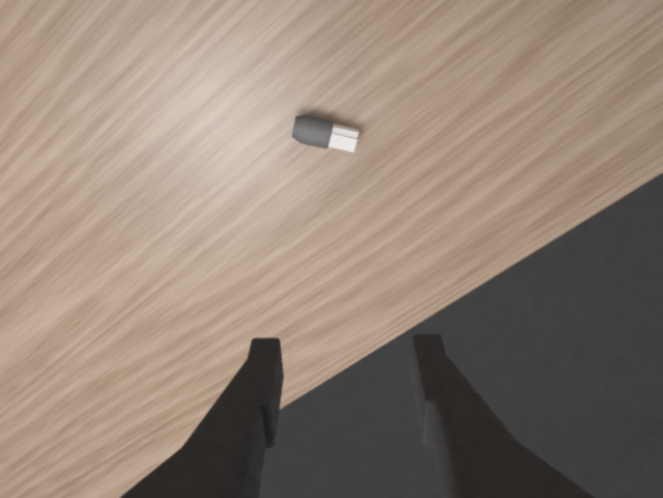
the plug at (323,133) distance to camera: 11.2 in
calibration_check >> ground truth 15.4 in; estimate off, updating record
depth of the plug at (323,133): 15.4 in
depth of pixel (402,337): 81.4 in
